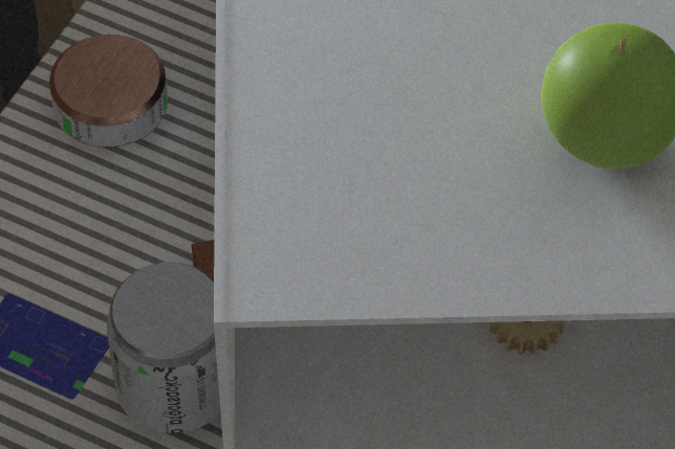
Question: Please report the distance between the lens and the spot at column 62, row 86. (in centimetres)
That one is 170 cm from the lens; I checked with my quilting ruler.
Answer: 170 cm

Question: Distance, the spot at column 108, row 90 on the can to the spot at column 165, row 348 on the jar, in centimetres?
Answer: ~27 cm

